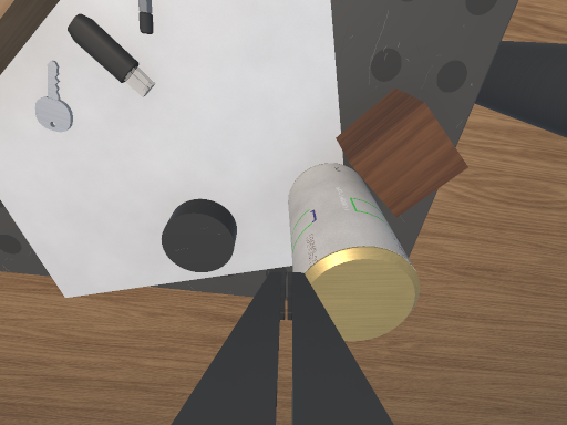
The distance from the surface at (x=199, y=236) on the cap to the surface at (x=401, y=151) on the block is 16.3 cm.
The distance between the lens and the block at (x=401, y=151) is 20.1 cm.
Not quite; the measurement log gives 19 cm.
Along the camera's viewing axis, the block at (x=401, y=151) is 19 cm out.
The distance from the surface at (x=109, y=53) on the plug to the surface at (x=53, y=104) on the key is 5.8 cm.
